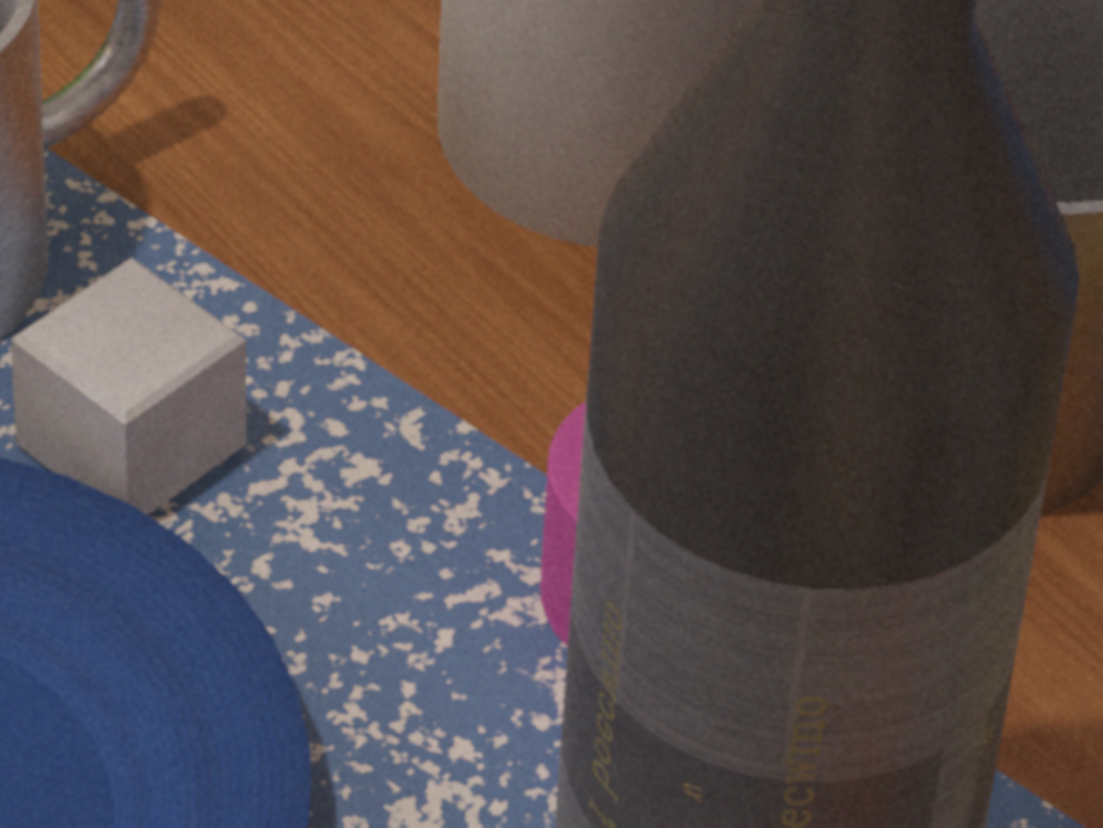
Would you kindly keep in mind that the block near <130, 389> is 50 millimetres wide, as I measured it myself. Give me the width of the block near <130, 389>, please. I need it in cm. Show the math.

Actual span = 5.0 cm (from the question)
Answer: 5.0 cm
